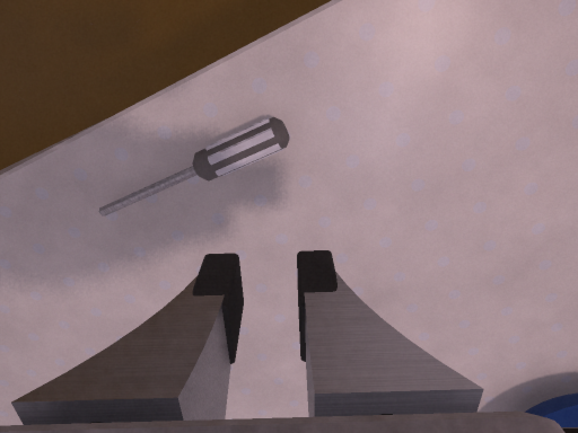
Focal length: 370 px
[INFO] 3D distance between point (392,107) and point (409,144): 0.022 m
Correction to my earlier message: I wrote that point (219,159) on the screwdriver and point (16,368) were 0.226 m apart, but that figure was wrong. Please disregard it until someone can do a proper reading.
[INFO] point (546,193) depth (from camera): 0.201 m
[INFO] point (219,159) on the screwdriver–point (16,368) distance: 0.237 m
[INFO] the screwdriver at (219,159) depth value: 0.178 m
